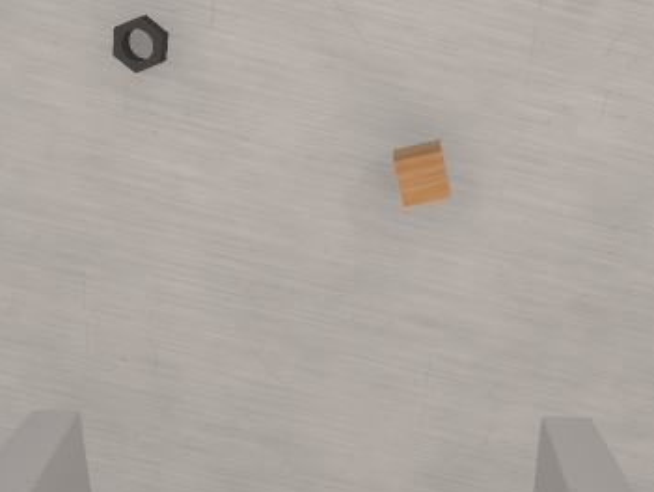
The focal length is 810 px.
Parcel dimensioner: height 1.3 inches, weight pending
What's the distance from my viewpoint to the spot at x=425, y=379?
20.1 inches
